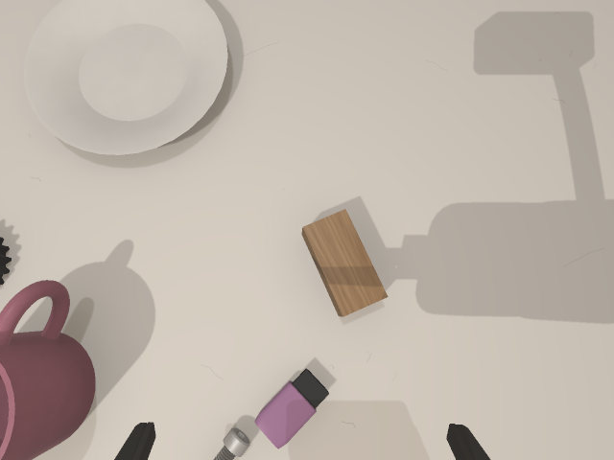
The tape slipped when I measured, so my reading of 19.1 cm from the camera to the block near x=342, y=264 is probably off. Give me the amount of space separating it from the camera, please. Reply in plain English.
That's 24.6 cm.
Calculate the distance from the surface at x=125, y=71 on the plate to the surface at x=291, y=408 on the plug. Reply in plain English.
It comes to 28.2 cm.
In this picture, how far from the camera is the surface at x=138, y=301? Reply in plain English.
It's 26 cm away.
